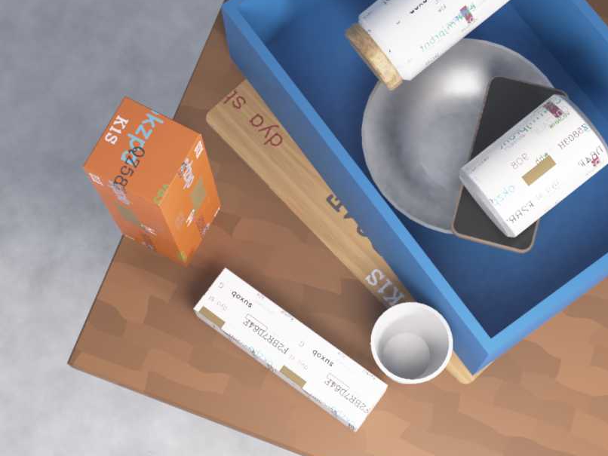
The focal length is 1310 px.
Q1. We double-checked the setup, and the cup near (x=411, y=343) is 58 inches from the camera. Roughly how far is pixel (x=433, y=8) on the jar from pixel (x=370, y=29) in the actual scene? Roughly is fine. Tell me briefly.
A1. I get 3 inches.

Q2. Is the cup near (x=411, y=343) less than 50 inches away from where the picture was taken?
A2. No

